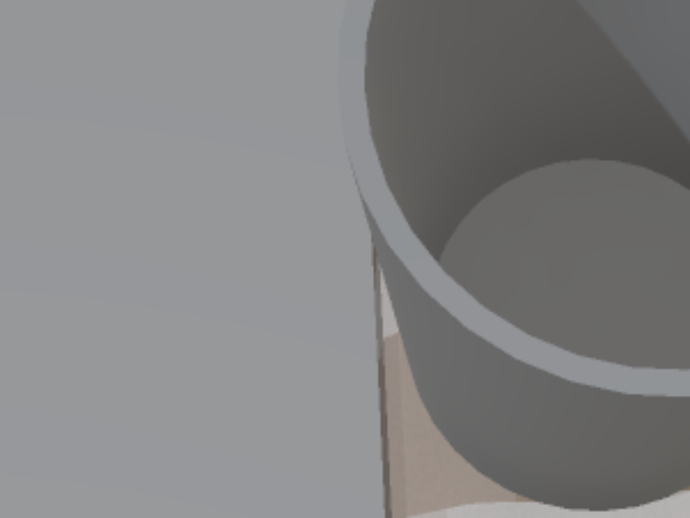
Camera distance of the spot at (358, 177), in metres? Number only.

0.472

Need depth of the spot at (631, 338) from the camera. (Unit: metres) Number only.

0.581

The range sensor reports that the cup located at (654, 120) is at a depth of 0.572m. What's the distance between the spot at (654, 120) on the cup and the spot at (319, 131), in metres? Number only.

0.971

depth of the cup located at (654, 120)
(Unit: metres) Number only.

0.572

